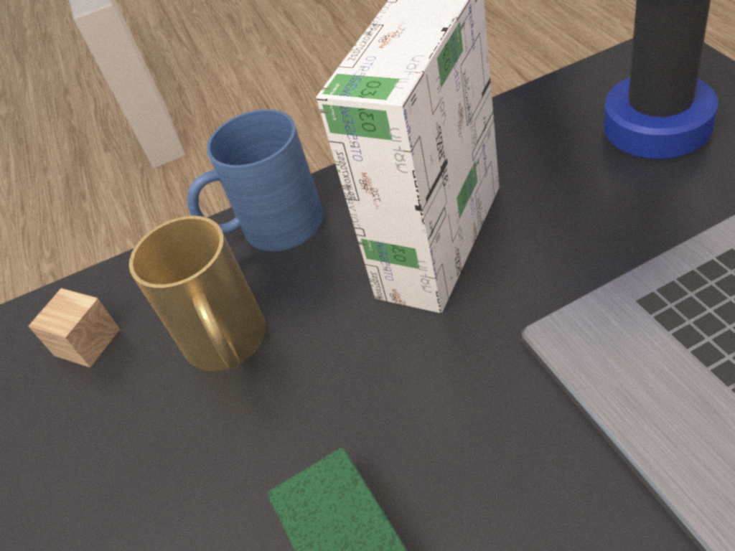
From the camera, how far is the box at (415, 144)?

I'd estimate 18.8 inches.

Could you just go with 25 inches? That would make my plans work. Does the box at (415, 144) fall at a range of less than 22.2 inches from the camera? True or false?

true

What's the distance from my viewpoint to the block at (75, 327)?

24 inches, roughly.

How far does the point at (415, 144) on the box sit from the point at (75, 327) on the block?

They're about 13.2 inches apart.

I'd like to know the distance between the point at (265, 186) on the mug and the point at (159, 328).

I get 6.3 inches.

